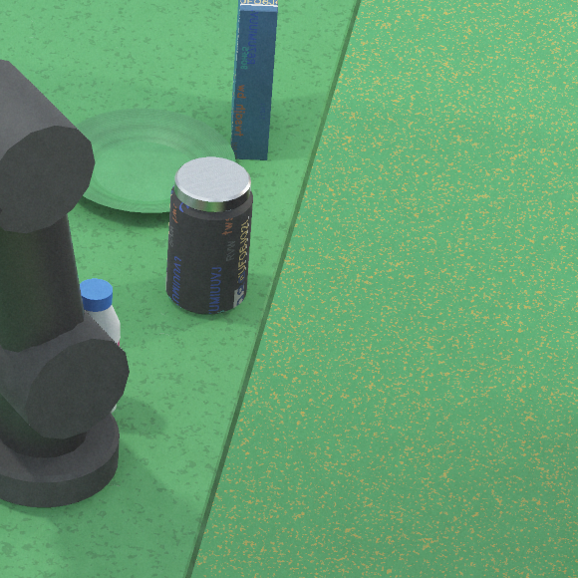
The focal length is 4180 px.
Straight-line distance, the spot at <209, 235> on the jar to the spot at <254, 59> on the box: 0.25 m.
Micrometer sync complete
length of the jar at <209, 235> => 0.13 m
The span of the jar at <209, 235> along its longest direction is 0.13 m.
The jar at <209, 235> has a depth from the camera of 3.39 m.
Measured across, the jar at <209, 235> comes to 0.07 m.
